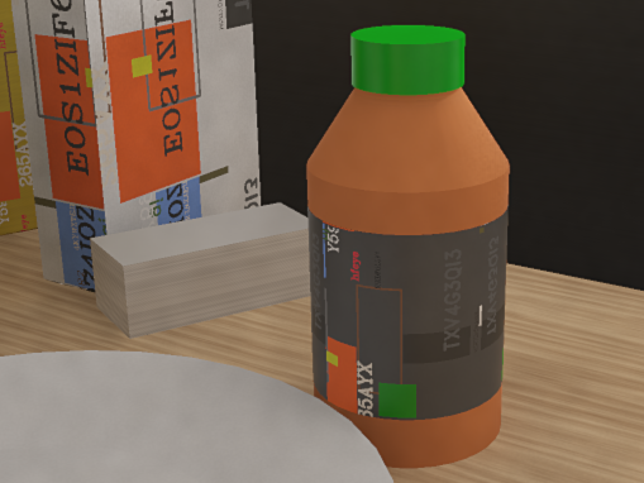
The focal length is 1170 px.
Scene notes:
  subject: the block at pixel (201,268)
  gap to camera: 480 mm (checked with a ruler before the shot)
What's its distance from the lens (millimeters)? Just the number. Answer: 480
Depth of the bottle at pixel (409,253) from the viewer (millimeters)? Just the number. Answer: 346
